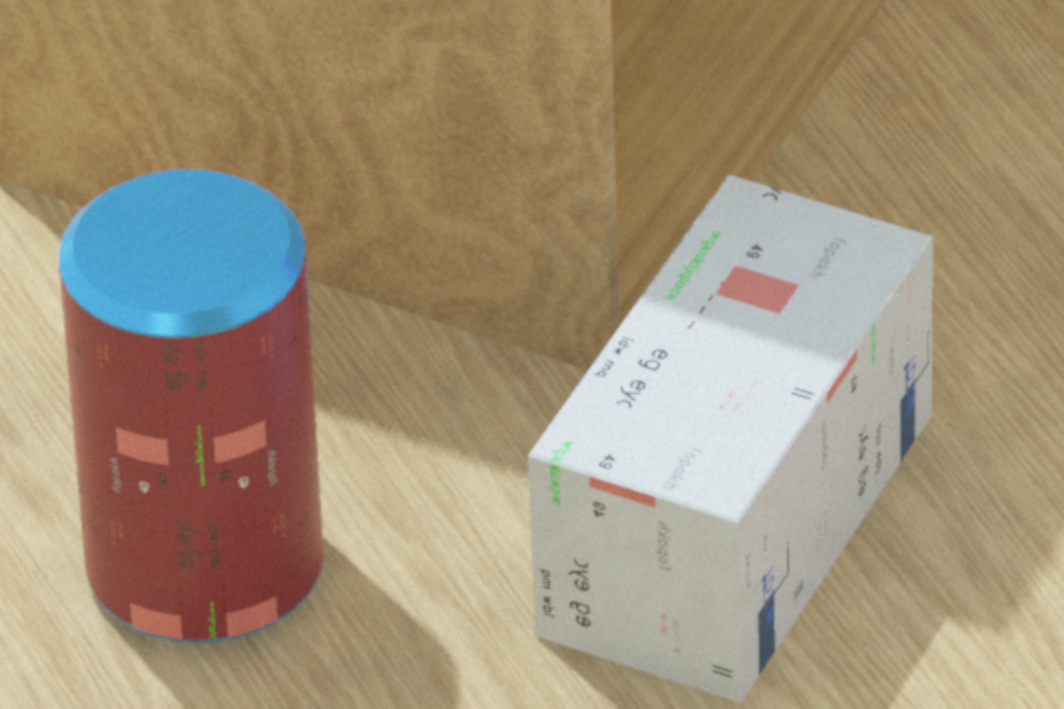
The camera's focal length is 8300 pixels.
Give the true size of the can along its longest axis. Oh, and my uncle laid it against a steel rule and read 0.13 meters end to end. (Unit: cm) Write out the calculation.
Real span ≈ 13.0 cm (your figure)
So the length is 13.0 cm.
